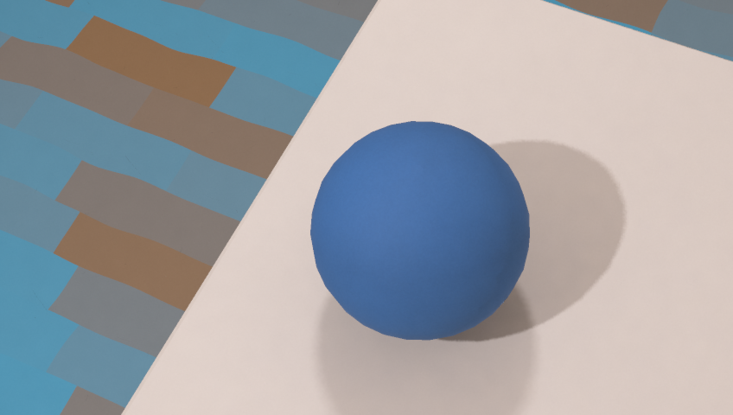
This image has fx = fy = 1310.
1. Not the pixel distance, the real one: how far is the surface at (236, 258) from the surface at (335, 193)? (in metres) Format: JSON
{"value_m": 0.069}
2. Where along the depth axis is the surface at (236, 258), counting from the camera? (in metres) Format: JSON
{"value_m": 0.438}
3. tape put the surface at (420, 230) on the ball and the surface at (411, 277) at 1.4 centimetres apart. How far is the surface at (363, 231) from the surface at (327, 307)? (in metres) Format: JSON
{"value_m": 0.063}
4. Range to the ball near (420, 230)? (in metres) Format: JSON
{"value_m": 0.374}
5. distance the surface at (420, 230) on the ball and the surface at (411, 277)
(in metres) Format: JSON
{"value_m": 0.014}
